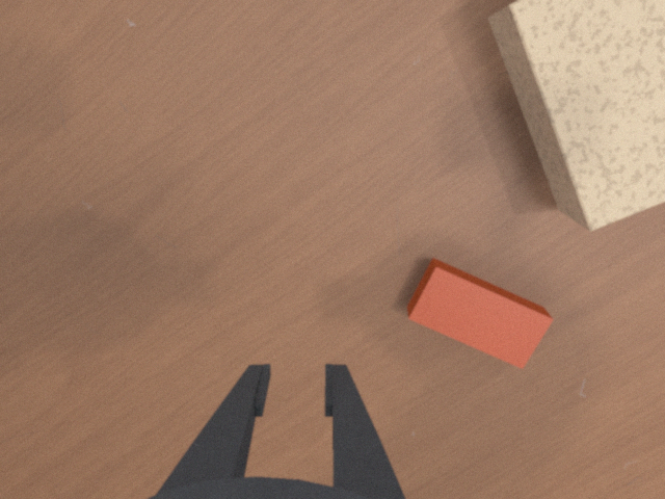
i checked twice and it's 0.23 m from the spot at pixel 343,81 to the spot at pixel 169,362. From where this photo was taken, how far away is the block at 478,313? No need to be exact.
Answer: 0.35 m.
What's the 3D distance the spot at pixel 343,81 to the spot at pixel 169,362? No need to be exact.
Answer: 0.23 m.
